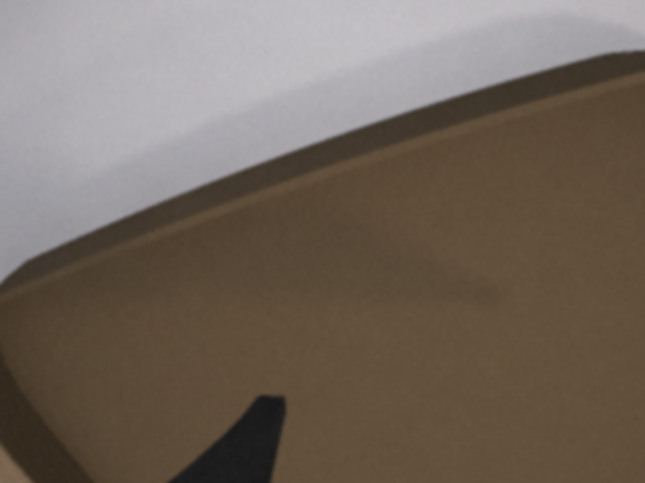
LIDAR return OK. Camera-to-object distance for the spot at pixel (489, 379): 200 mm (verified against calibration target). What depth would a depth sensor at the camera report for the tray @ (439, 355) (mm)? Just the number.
198
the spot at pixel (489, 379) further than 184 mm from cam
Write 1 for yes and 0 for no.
1
